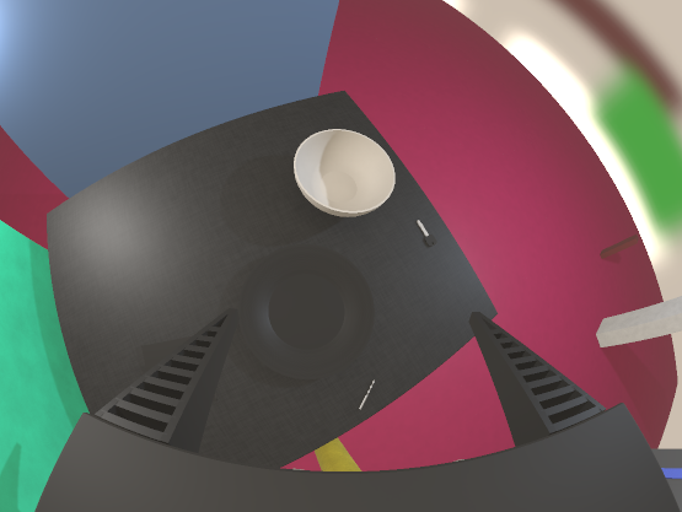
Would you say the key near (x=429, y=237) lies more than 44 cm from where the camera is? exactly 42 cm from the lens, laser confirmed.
no

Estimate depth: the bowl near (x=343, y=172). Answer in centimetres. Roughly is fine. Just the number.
42

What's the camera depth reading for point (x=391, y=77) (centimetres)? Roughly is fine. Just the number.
168

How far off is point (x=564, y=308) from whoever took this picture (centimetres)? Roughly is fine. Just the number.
138

